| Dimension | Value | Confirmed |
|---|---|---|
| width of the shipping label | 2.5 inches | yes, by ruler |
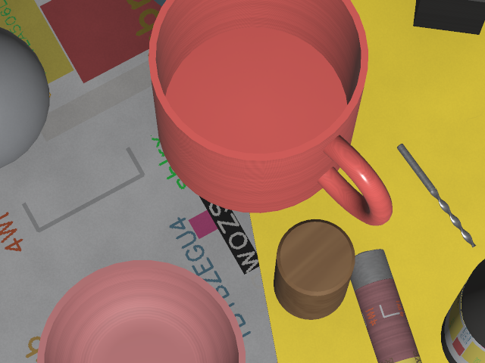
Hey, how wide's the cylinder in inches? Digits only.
1.3

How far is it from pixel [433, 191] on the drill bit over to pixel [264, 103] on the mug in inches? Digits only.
3.4

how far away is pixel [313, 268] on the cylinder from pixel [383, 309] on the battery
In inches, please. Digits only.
2

